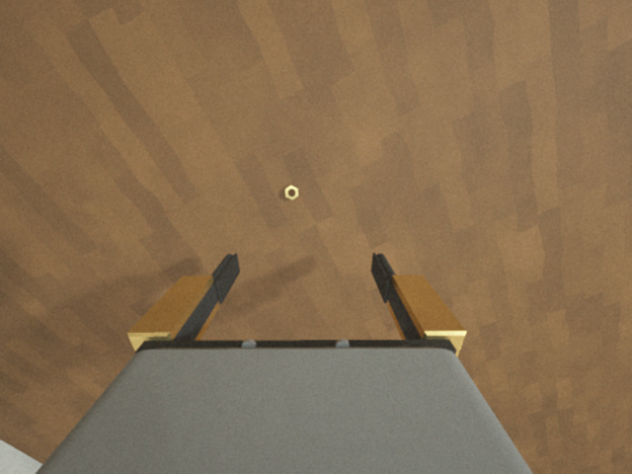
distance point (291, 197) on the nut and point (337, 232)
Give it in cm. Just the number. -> 4.9
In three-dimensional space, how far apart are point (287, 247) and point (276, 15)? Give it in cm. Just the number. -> 15.7
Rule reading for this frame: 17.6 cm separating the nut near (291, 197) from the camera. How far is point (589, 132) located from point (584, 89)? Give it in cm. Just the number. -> 3.2
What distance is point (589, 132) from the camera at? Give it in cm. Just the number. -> 17
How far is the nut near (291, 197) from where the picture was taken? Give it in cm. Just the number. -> 17.6
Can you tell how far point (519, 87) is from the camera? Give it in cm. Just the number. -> 15.8
